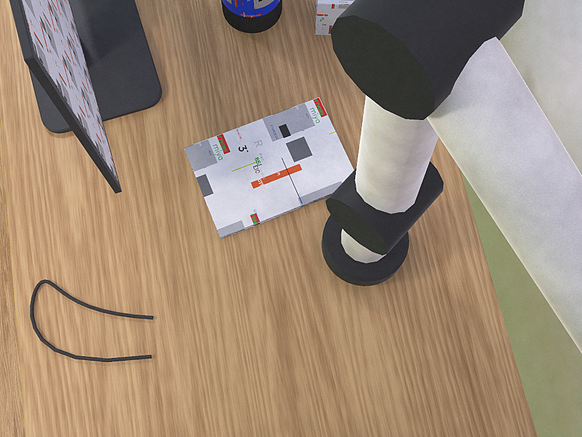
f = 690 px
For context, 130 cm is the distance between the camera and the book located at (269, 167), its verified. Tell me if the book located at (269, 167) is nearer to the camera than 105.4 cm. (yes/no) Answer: No.
